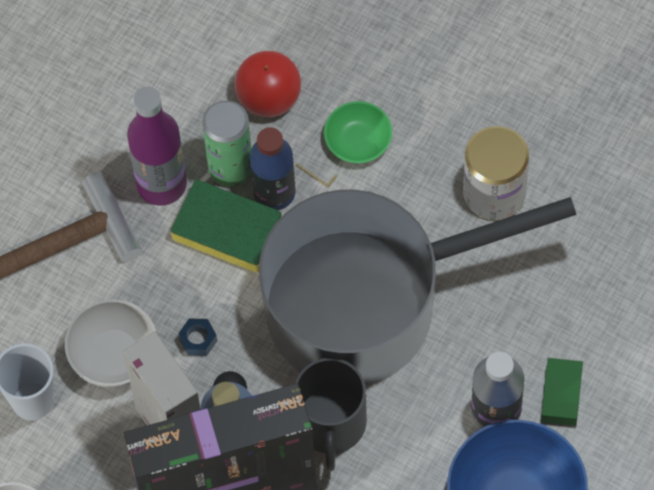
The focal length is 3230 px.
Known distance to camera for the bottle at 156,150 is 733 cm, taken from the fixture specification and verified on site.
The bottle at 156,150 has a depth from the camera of 733 cm.
